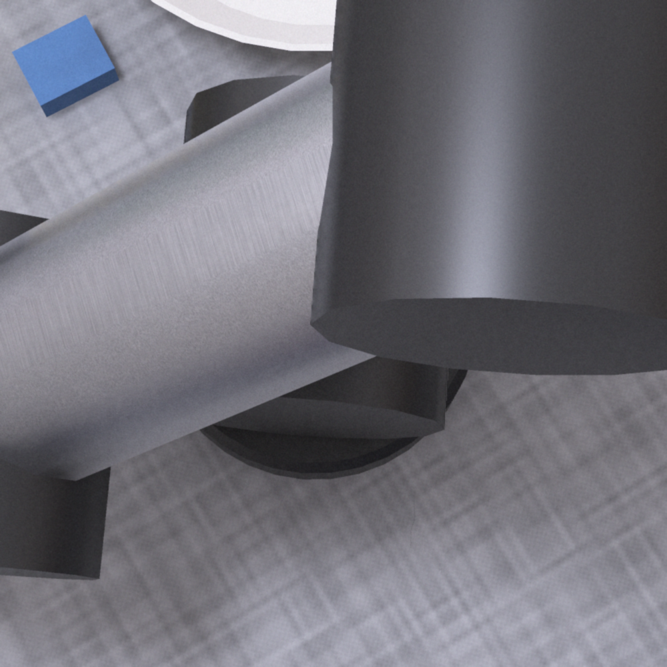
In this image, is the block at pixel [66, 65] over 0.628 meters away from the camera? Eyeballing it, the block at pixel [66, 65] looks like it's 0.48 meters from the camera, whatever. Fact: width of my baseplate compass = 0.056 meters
Yes.
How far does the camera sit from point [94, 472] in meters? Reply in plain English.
The z-distance from the camera to point [94, 472] is 0.553 meters.
